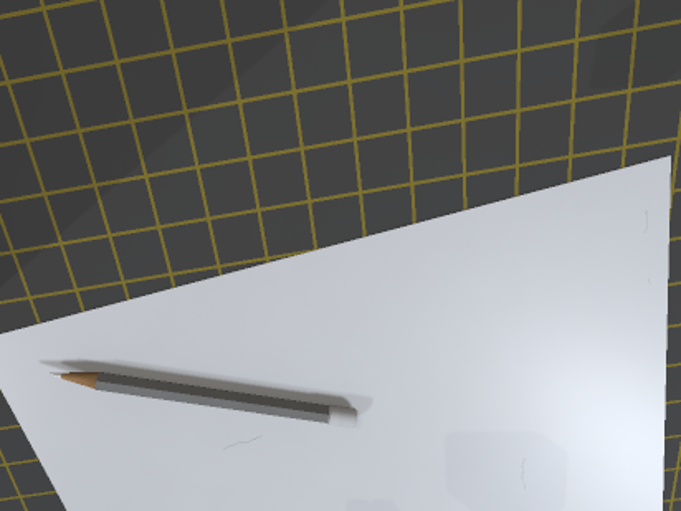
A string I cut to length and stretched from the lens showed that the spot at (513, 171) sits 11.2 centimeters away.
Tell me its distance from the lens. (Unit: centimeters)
11.2 centimeters
